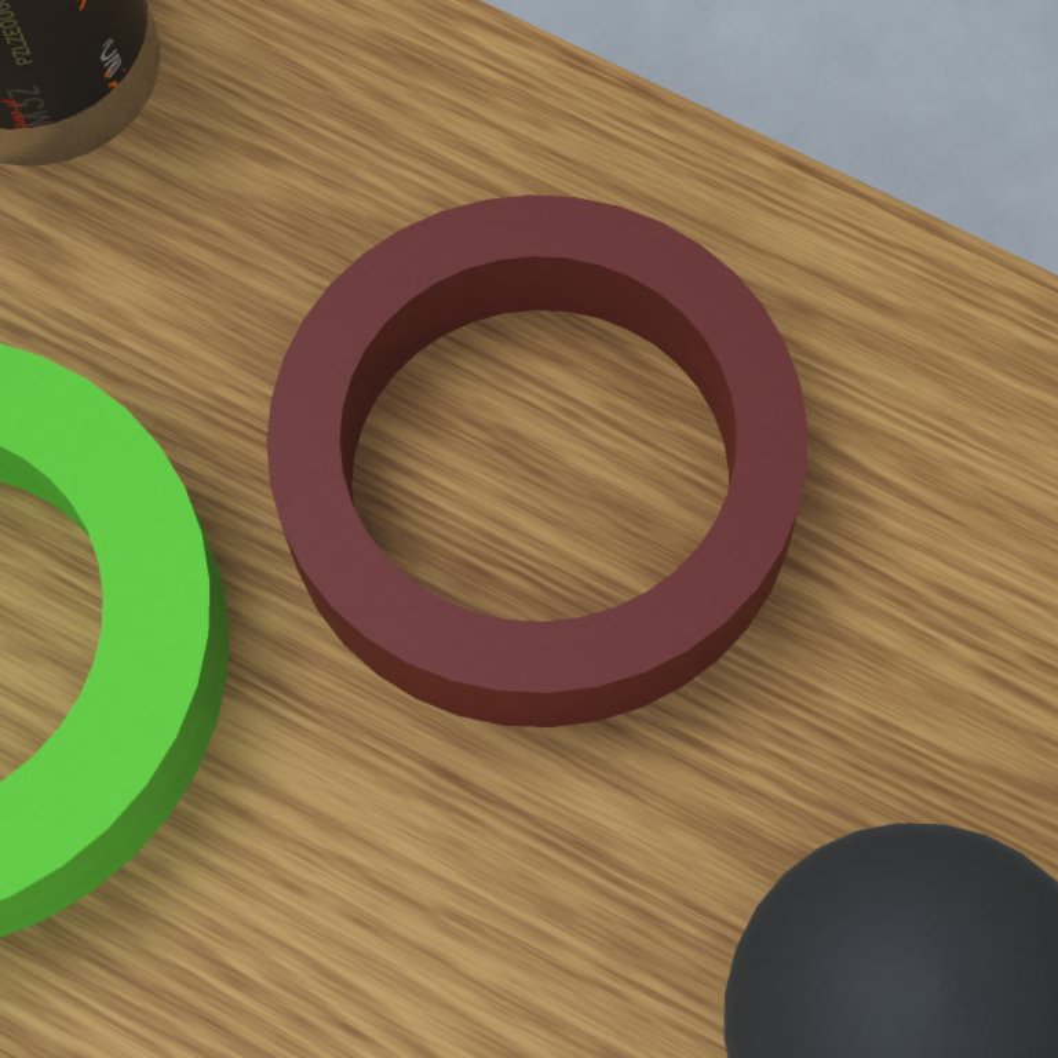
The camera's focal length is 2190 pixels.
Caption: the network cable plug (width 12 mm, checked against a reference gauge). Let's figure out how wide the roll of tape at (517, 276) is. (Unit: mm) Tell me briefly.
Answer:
Edge to edge, the roll of tape at (517, 276) spans 103 mm.
